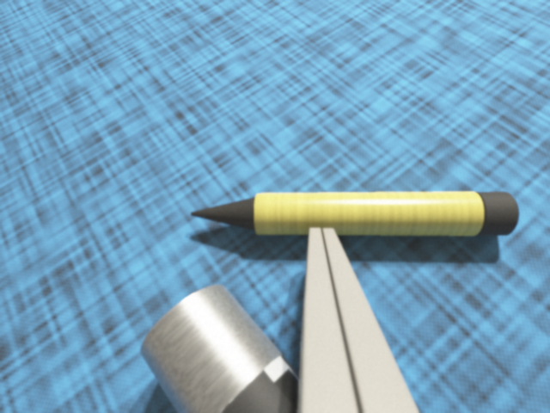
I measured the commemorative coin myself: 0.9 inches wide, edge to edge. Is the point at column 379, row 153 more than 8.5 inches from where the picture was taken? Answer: no
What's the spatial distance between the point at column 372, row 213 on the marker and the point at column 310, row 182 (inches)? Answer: 1.4
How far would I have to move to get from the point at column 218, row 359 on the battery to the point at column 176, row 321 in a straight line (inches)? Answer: 0.6
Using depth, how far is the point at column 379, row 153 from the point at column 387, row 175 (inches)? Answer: 0.5
